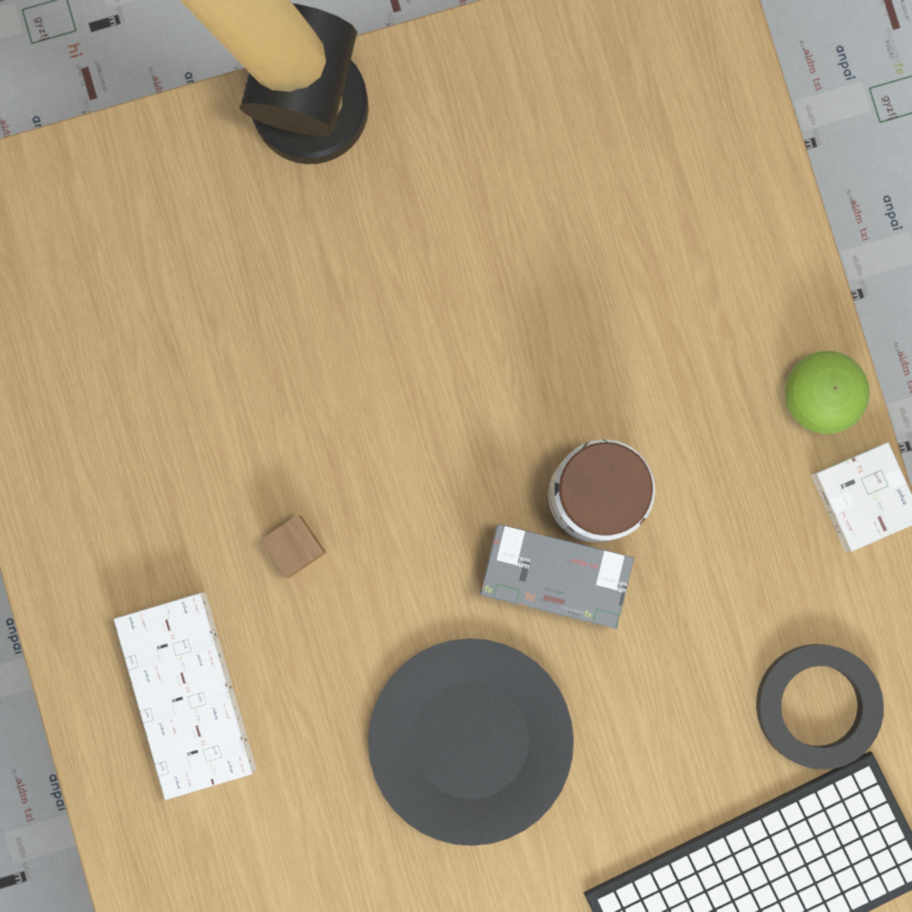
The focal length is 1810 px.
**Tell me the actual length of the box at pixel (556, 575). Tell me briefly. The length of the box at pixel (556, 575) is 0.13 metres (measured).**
The true length of the box at pixel (556, 575), not its pixel size, is 0.13 metres.

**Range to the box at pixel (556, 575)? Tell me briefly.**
In camera coordinates, the box at pixel (556, 575) has a depth of 1.66 metres.

